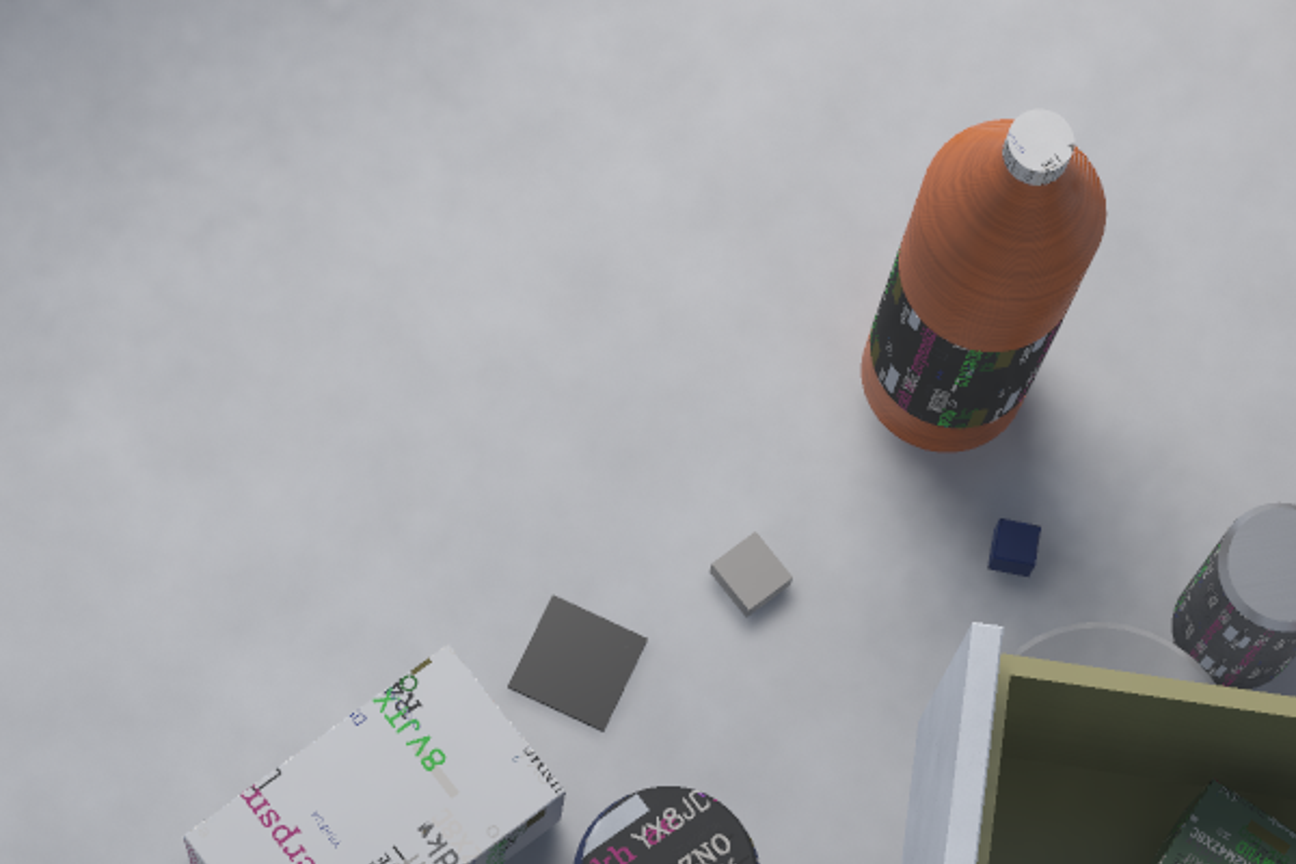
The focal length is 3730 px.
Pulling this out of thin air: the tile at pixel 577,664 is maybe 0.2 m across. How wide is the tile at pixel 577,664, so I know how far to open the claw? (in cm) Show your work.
Depth ≈ 189.9 cm
Edges: (529, 640), (625, 685)
Span in the image = √((625 - 529)² + (685 - 640)²) = 106 px
Physical span = depth × span in the image / focal length = 189.9 × 106 / 3730 = 5.4 cm
